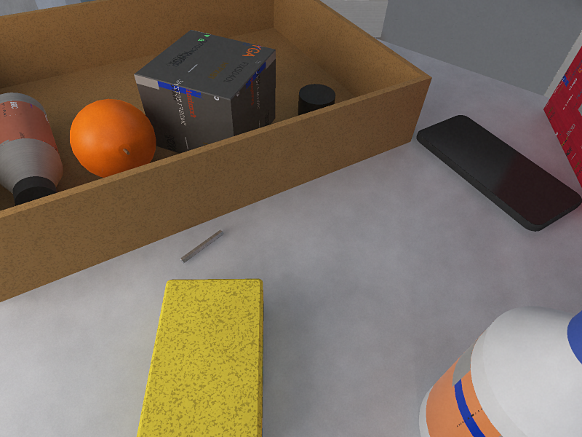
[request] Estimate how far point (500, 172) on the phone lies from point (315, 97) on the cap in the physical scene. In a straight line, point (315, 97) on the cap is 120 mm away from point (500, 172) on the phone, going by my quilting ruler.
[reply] The distance from point (315, 97) on the cap to point (500, 172) on the phone is 120 mm.
